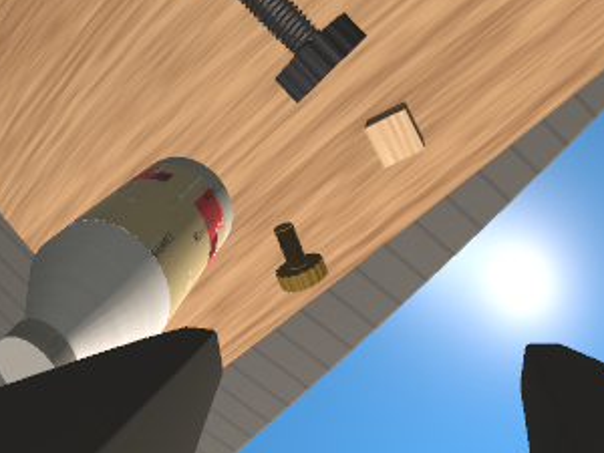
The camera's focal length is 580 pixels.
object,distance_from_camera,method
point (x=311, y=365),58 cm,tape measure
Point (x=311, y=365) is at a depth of 58 cm.
